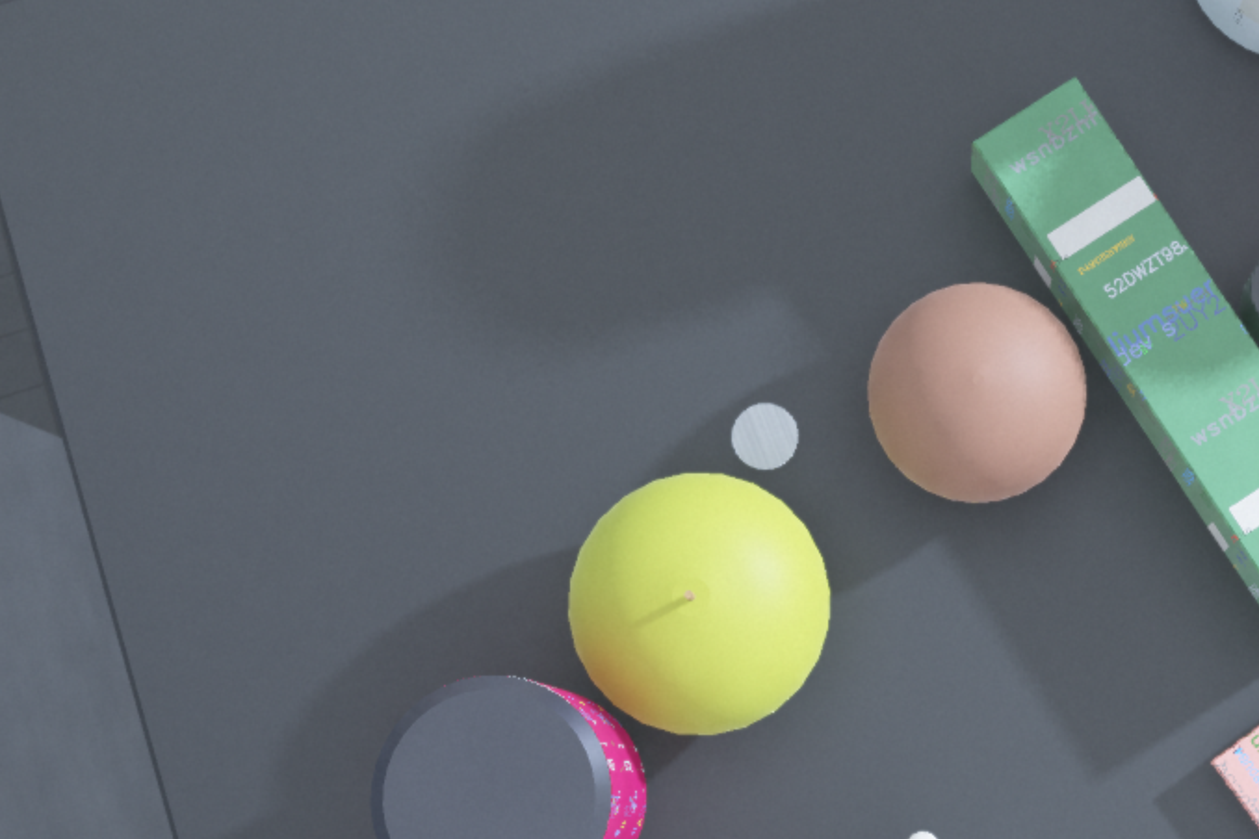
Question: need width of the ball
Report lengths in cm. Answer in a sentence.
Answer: That'd be about 6.5 cm.

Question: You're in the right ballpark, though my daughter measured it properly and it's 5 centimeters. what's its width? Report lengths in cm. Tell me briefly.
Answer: Using the given value, 5 cm.

